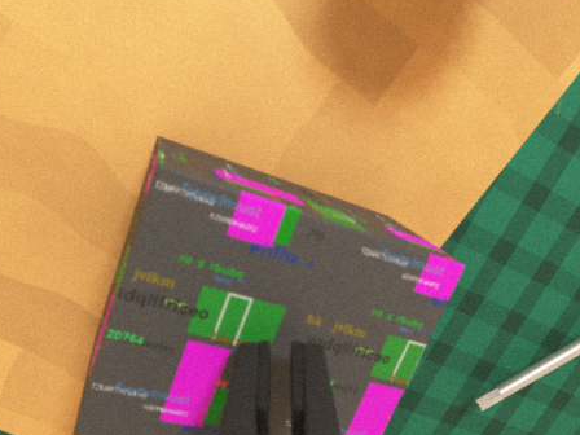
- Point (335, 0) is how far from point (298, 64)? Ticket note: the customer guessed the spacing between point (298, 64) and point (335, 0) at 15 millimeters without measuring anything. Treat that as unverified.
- Roughly 21 millimeters
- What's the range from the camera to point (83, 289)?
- Roughly 162 millimeters
